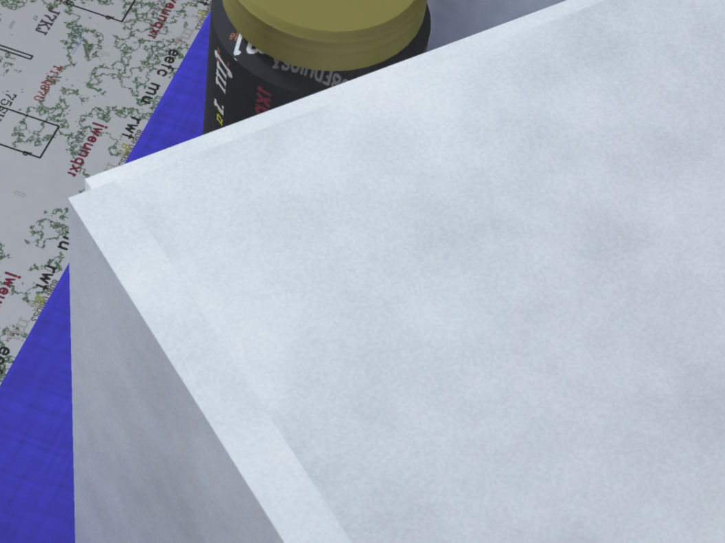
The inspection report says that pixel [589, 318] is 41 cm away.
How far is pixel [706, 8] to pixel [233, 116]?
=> 14.5 cm.
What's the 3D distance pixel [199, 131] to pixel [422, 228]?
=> 26.5 cm.
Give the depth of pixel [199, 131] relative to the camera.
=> 67.2 cm.
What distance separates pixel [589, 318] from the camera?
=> 41 cm.
